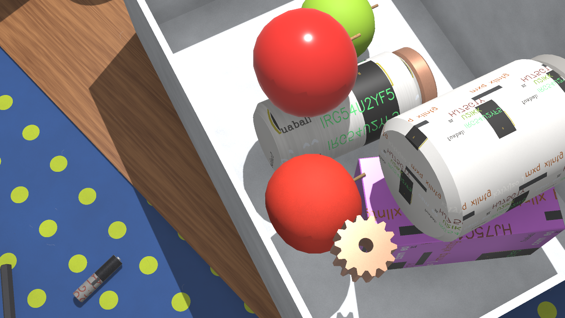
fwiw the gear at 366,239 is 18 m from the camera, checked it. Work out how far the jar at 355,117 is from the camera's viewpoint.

20.9 inches

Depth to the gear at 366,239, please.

I think there's been a mix-up: it looks like 17.7 inches, not 18 m.

